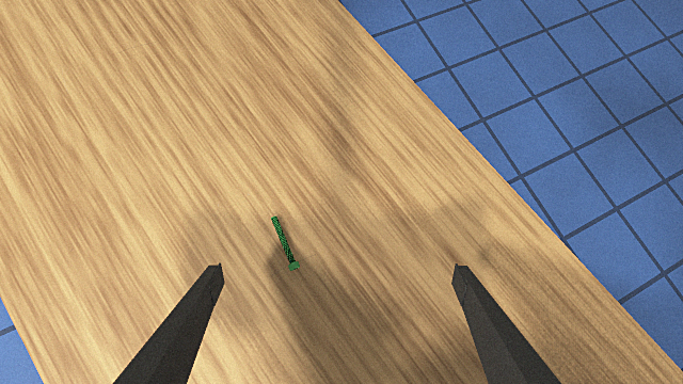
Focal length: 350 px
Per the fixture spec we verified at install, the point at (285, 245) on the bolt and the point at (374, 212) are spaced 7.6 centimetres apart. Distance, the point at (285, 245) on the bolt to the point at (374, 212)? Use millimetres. The point at (285, 245) on the bolt and the point at (374, 212) are 76 mm apart.
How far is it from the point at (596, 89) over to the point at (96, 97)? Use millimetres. The direct distance between the point at (596, 89) and the point at (96, 97) works out to 466 mm.
